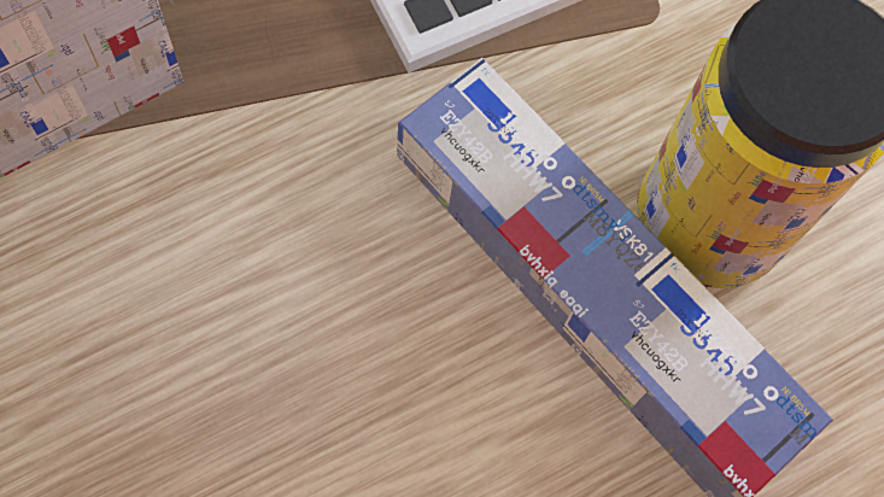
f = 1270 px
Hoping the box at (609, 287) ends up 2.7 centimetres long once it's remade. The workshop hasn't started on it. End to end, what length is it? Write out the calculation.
Distance ≈ 48.4 cm
Edge pixels: (428, 100), (781, 469)
Size in the image = √((781 − 428)² + (469 − 100)²) = 511 px
Actual size = distance × size in the image / focal length = 48.4 × 511 / 1270 = 19.5 cm
